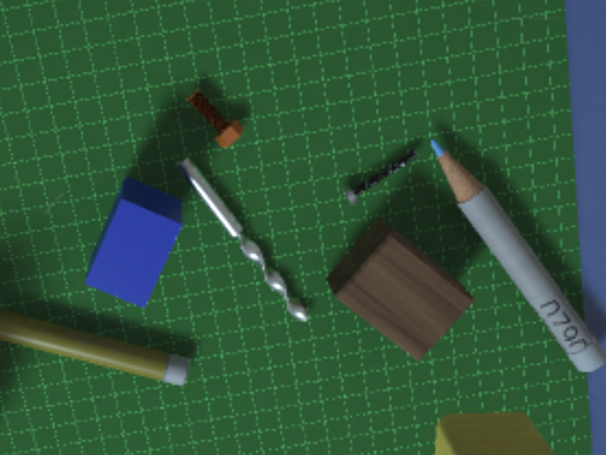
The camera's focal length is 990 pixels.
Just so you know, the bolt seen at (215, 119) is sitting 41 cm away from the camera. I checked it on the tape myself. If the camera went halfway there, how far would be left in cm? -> 20.5 centimeters
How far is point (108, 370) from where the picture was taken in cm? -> 44.1 centimeters
